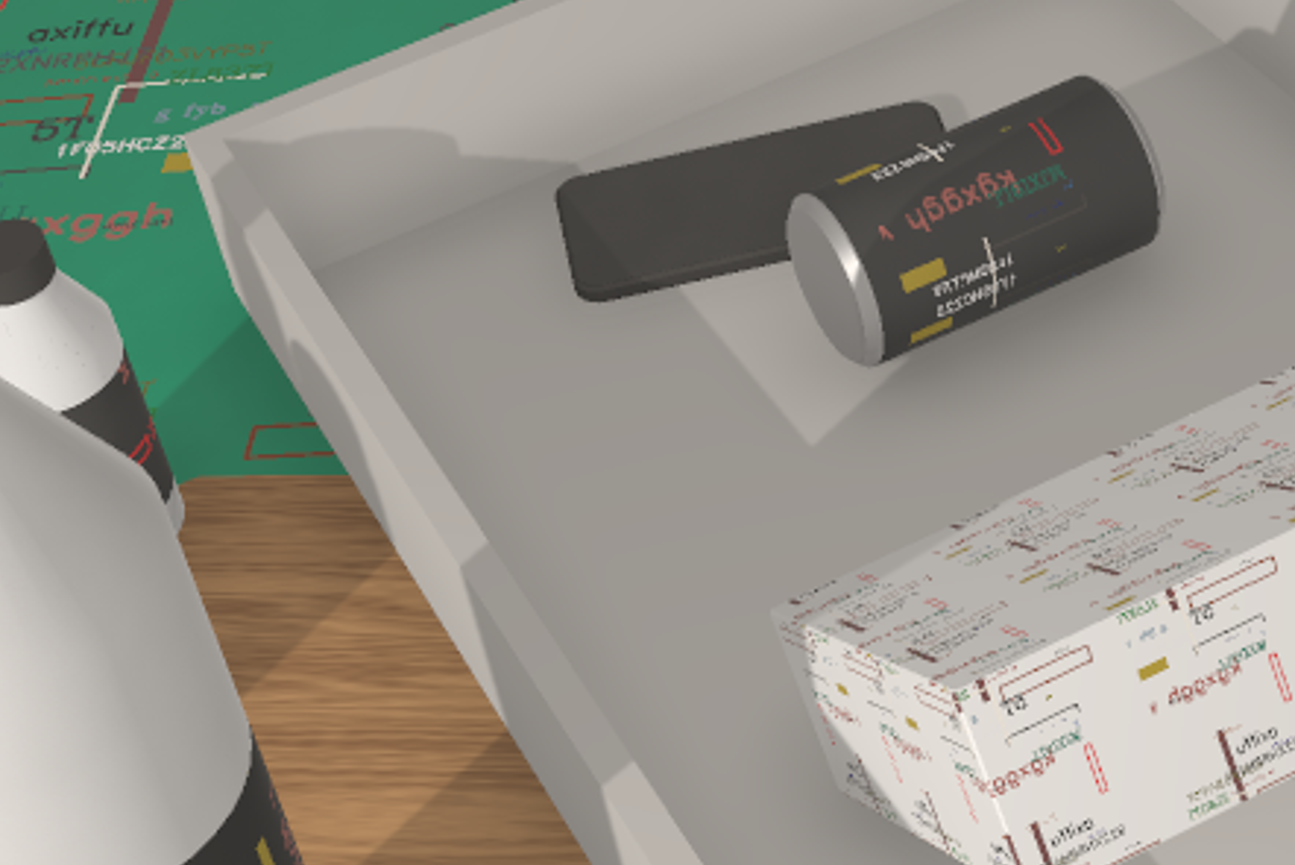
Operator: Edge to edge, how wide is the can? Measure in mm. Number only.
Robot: 63
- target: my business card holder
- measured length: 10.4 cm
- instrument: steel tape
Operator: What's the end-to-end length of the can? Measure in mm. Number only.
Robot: 132
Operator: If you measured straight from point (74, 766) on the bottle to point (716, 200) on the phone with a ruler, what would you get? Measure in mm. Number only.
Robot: 494
